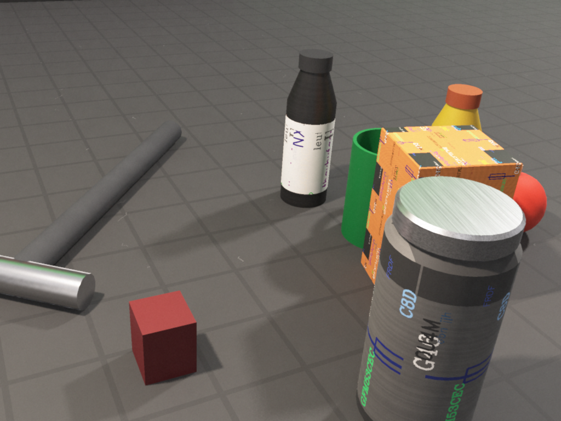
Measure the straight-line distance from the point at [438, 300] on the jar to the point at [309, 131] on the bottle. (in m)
0.289

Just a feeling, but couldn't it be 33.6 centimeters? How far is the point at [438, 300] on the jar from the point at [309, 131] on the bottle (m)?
0.289

